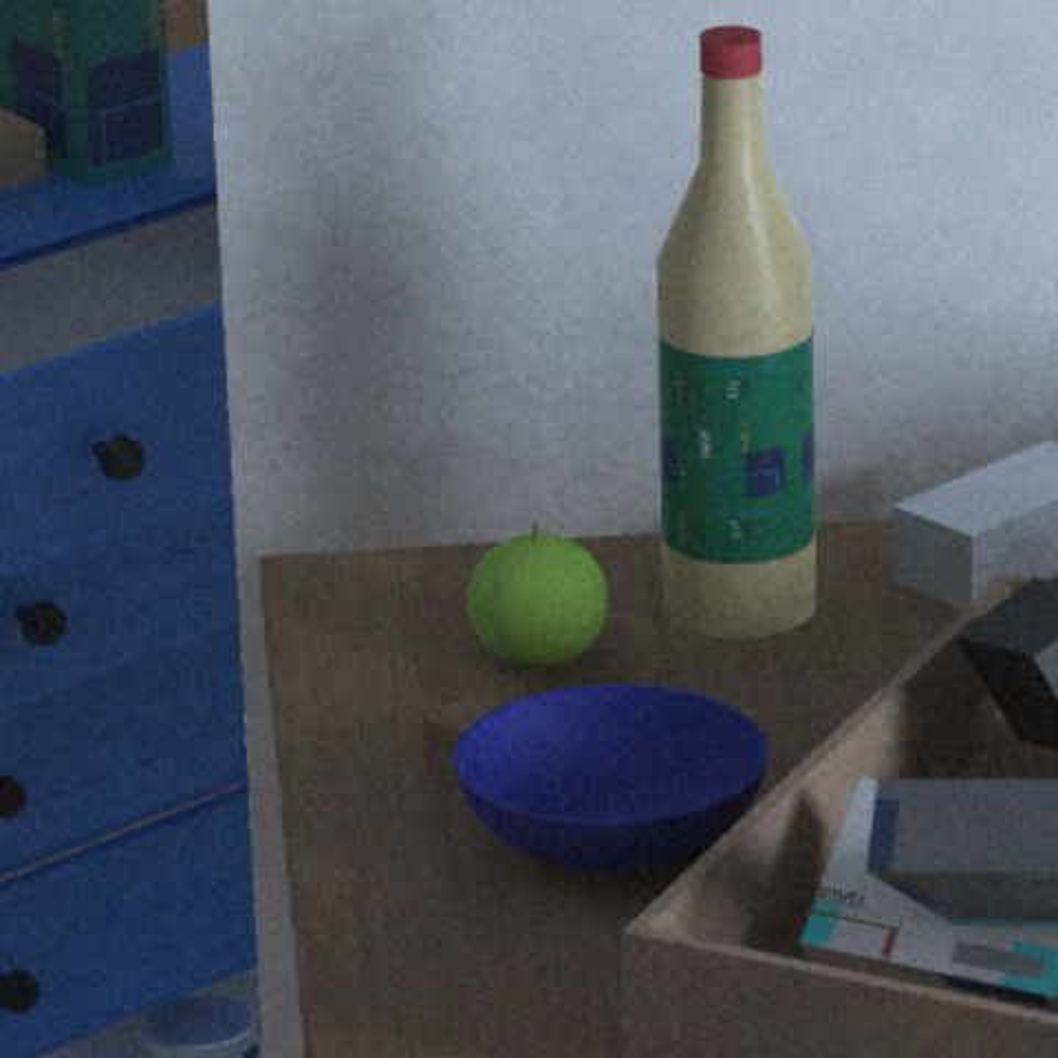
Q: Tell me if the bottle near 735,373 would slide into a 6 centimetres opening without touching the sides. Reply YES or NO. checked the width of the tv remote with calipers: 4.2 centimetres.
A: NO
